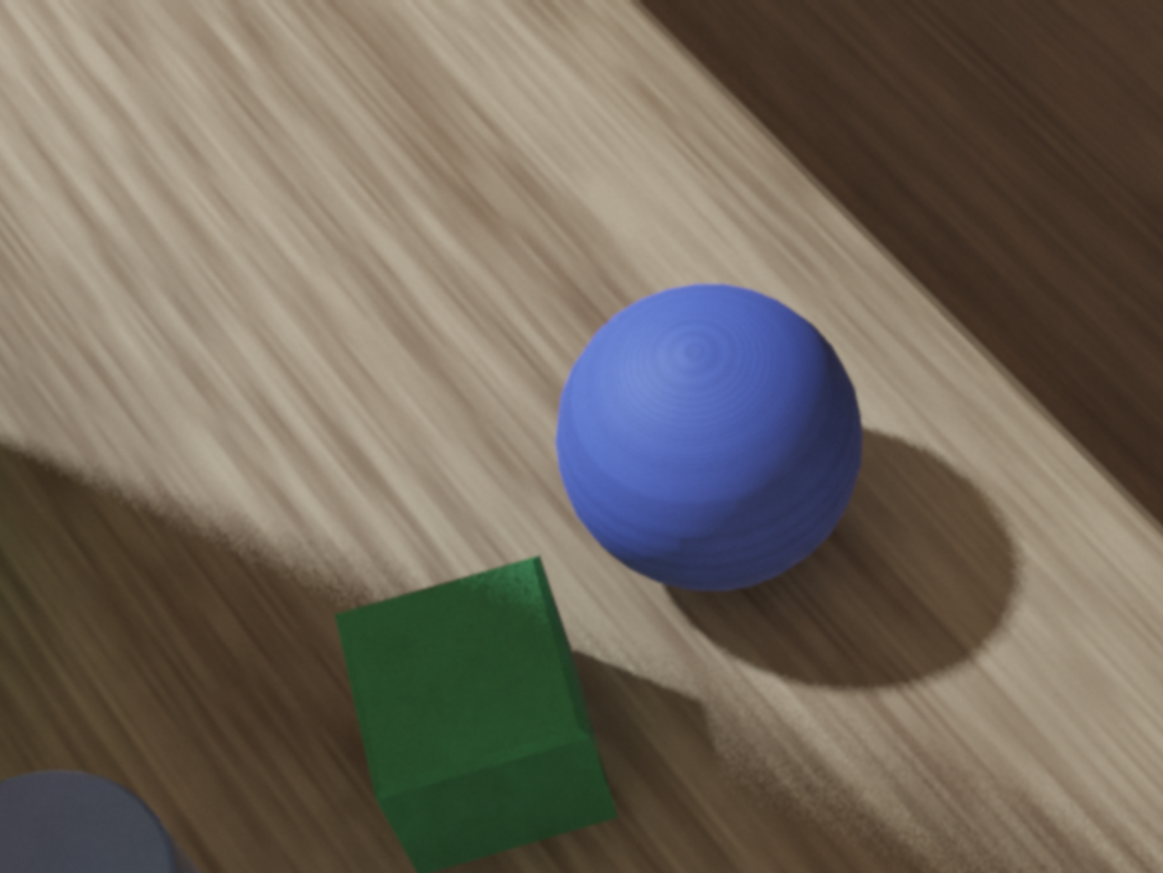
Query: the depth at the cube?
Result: approx. 28.9 centimetres
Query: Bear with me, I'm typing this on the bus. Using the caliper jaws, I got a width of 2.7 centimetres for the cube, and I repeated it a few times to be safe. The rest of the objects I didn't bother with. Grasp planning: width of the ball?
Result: approx. 3.9 centimetres
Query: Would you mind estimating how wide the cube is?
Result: 2.7 centimetres
